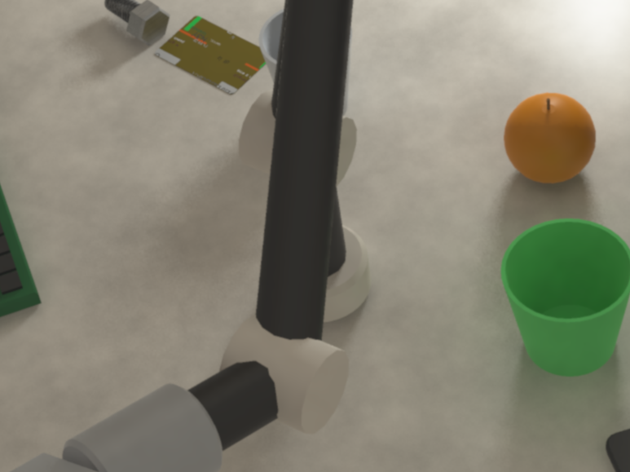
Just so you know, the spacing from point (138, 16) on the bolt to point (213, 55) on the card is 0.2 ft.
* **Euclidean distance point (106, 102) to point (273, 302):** 1.4 ft.
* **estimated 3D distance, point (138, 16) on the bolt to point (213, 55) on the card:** 0.2 ft.
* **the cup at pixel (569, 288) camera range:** 4.6 ft.
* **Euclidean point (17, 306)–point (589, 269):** 1.2 ft.
